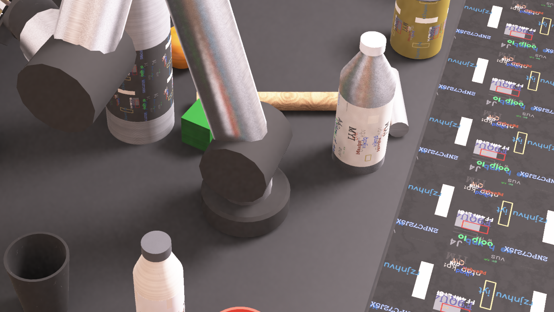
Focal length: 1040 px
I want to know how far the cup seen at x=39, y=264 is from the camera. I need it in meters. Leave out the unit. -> 1.138
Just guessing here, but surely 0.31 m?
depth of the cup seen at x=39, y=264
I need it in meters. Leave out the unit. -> 1.138
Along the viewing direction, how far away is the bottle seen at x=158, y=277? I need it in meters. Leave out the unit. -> 1.034
